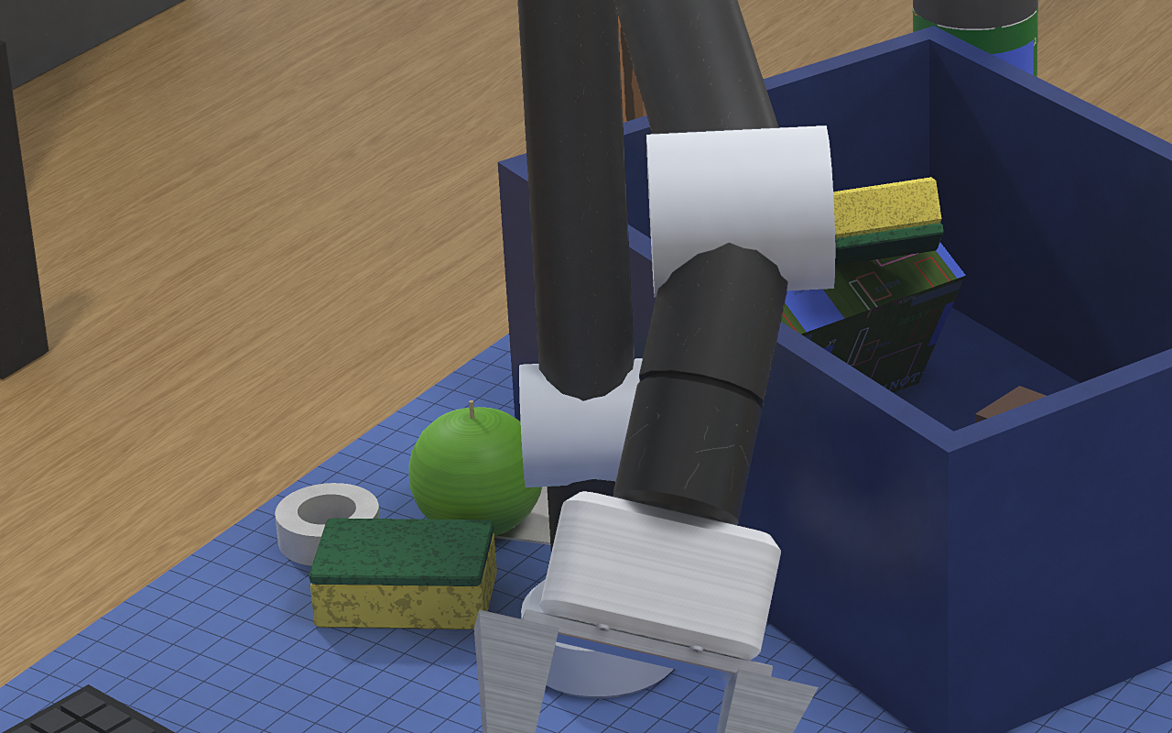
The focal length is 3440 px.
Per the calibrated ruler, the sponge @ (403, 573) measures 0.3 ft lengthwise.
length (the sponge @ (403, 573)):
0.3 ft
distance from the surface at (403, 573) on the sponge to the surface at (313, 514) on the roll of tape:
0.4 ft
